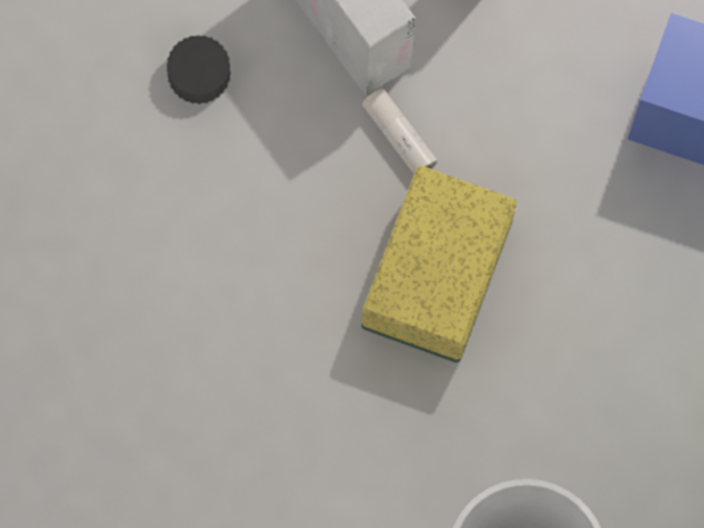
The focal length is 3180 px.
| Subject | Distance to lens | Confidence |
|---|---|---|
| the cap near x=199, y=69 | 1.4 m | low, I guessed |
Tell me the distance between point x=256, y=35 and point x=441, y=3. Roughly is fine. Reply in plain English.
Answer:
The distance from point x=256, y=35 to point x=441, y=3 is 0.1 m.
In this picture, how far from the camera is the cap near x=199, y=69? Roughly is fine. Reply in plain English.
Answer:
The range from the camera to the cap near x=199, y=69 is 1.7 m.
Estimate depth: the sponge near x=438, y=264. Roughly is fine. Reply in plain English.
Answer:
Along the camera's viewing axis, the sponge near x=438, y=264 is 1.7 m out.
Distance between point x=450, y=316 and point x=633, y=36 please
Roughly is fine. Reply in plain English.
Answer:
Measured point to point, point x=450, y=316 and point x=633, y=36 are 0.2 m apart.
